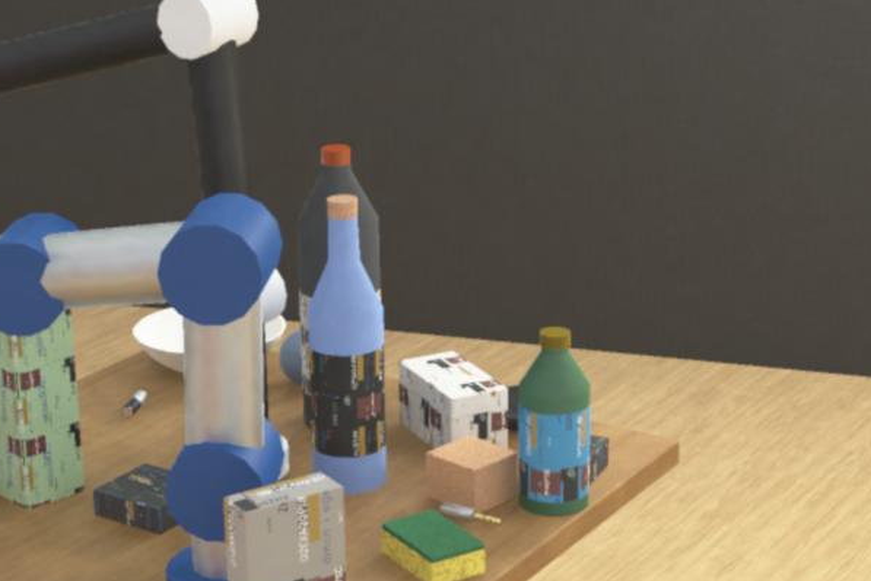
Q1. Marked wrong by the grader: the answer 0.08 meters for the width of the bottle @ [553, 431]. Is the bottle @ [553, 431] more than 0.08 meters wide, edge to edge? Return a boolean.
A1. False

